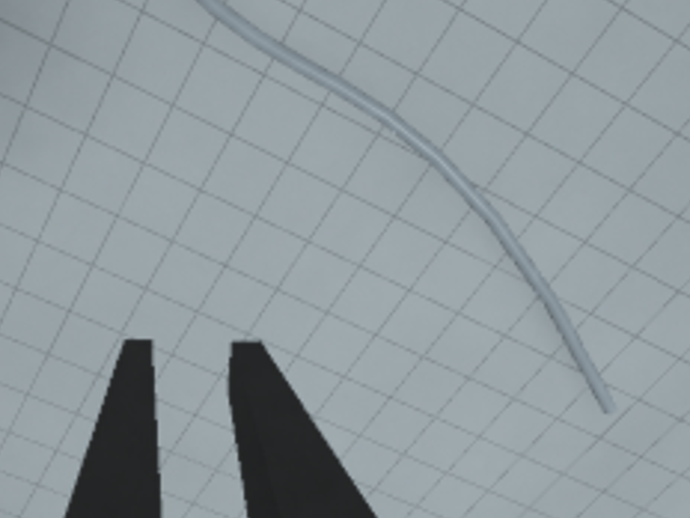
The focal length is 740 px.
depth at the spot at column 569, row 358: 26.9 cm
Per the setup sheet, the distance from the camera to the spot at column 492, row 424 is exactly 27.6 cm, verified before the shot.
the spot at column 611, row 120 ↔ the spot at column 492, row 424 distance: 10.6 cm
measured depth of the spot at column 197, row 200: 21.7 cm
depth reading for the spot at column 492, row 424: 27.6 cm
